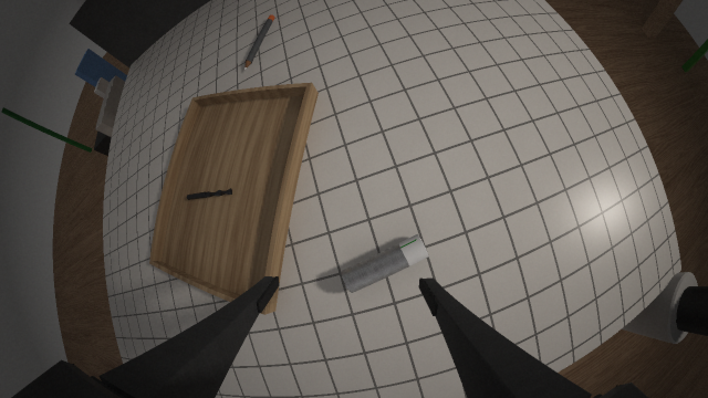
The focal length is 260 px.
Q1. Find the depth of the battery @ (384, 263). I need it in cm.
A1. about 19.5 centimetres

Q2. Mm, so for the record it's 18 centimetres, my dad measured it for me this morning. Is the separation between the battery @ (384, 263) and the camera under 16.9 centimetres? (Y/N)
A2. N

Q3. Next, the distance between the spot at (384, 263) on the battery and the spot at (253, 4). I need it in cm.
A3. about 44.5 centimetres

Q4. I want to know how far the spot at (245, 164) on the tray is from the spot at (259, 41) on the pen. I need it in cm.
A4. about 17.8 centimetres

